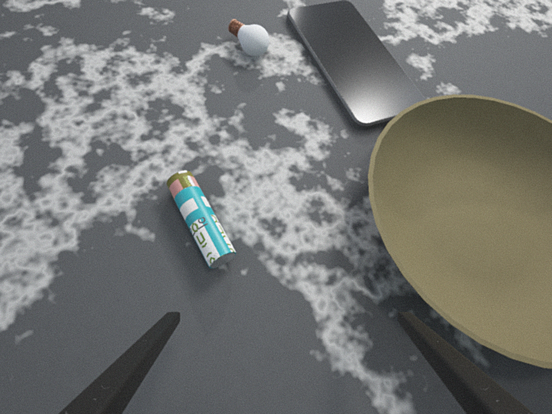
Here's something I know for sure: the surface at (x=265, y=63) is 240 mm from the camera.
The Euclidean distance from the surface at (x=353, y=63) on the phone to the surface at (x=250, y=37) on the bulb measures 75 mm.
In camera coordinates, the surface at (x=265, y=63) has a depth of 240 mm.
